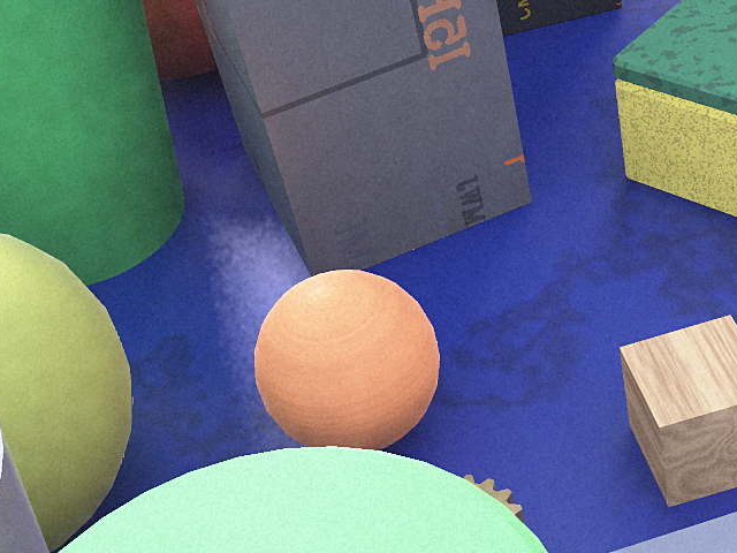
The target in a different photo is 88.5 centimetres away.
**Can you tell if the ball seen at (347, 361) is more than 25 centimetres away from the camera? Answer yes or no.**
yes

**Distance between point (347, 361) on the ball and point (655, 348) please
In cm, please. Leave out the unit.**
6.6

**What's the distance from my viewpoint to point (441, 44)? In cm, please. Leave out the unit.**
34.4

